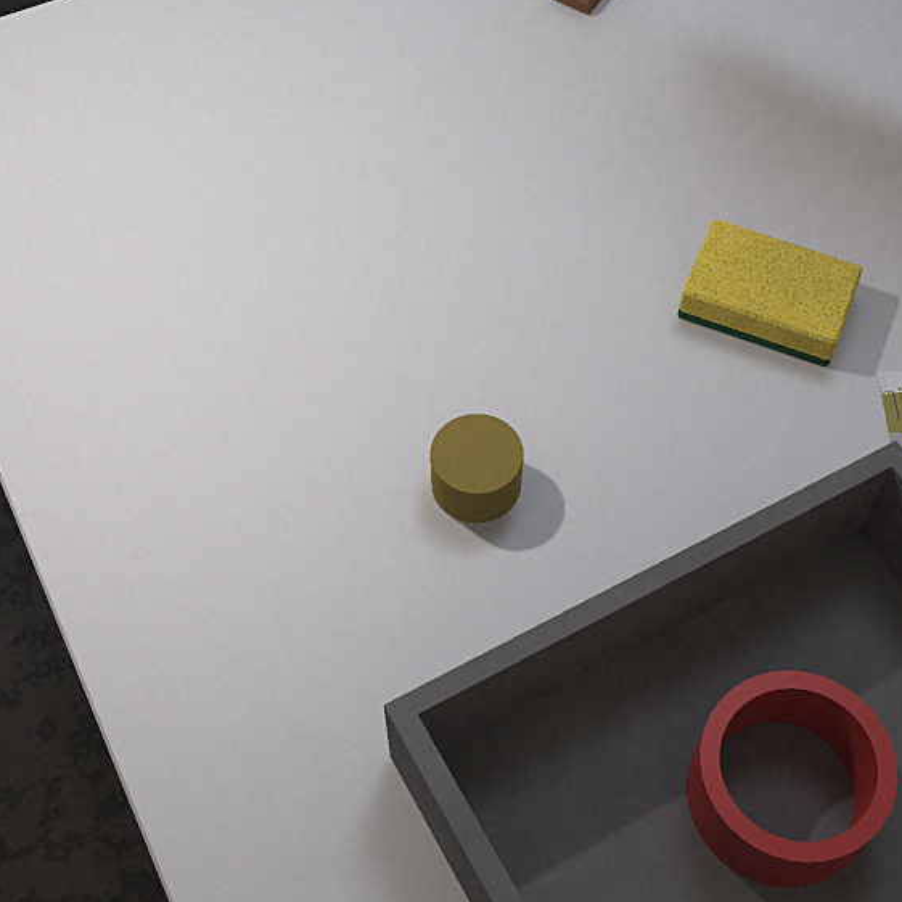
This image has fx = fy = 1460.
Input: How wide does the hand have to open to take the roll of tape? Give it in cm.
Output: 9.2 cm
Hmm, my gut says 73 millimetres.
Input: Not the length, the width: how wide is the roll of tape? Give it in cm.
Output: 9.2 cm
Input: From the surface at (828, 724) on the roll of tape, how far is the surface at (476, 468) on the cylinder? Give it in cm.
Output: 22.8 cm
